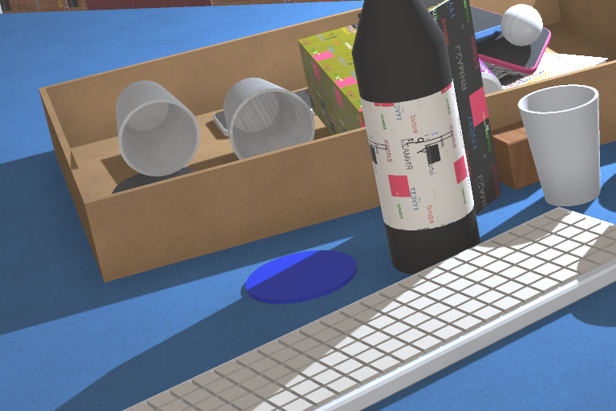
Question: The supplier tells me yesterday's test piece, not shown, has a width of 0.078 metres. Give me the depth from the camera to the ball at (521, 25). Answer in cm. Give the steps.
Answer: Physical size ≈ 4.1 cm
Edges: (500, 24), (541, 24)
Apparent size = 541 − 500 = 41 px
Focal length ≈ 1750 px
Distance = focal length × physical size / apparent size = 1750 × 4.1 / 41 = 175.0 cm
